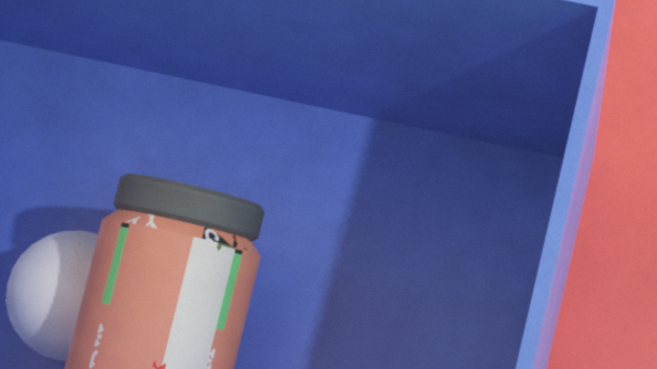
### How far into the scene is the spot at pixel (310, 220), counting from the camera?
approx. 75.2 cm

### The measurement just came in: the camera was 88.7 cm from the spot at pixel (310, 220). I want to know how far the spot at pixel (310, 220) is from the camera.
88.7 cm

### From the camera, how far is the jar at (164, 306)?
approx. 76.2 cm

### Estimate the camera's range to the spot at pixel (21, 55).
approx. 93.7 cm

